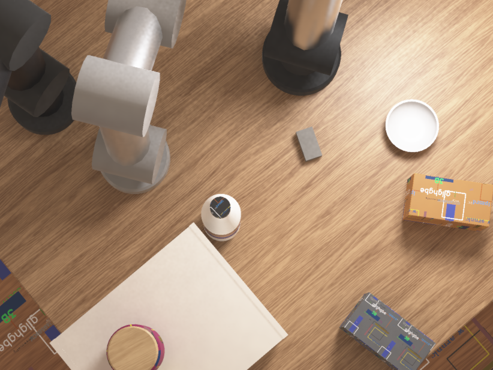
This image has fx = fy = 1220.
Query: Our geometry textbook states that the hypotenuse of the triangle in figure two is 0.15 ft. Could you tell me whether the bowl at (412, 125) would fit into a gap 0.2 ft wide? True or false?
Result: False
